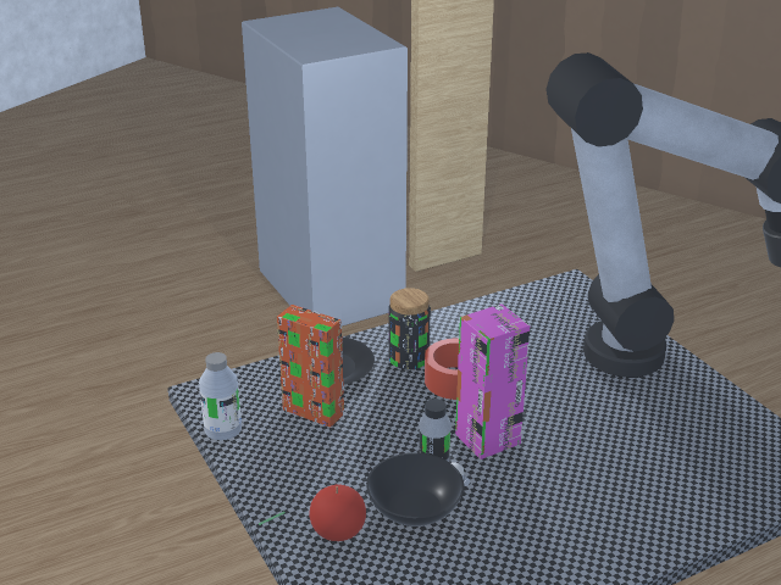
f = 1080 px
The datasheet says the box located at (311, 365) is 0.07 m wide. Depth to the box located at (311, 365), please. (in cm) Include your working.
True size ≈ 7.0 cm (given)
Edge pixels: (281, 367), (342, 364)
Size in the image = √((342 - 281)² + (367 - 364)²) = 61 px
Distance = focal length · true size / size in the image = 1080 · 7.0 / 61 = 123.9 cm
